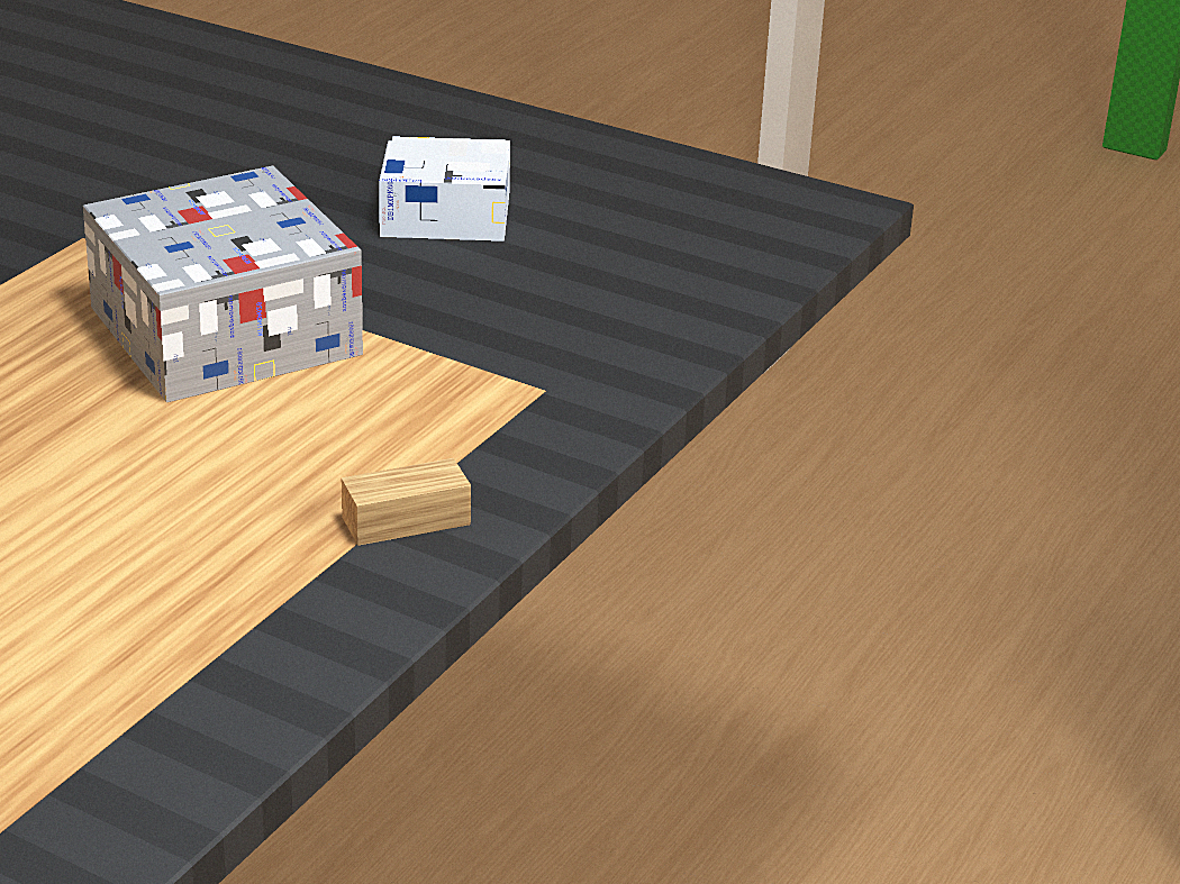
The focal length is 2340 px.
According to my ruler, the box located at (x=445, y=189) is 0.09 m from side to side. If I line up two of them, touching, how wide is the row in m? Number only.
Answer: 0.18
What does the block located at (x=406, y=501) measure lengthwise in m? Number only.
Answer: 0.07
